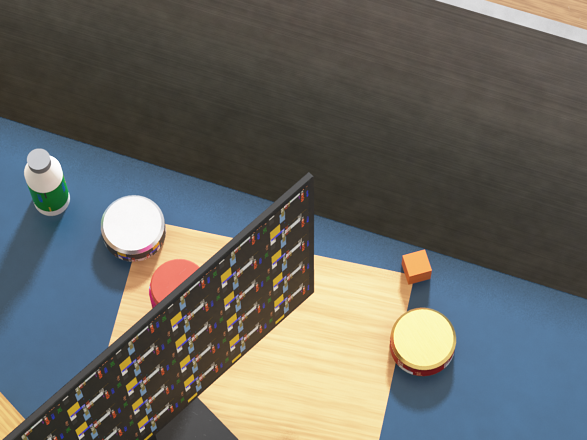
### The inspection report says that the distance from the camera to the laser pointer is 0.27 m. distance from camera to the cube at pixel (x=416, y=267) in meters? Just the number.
2.45

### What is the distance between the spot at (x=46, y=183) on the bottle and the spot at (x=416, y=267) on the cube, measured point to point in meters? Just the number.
0.5

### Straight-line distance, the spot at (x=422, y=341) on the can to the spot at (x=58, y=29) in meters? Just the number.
0.82

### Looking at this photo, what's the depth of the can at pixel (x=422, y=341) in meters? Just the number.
2.4

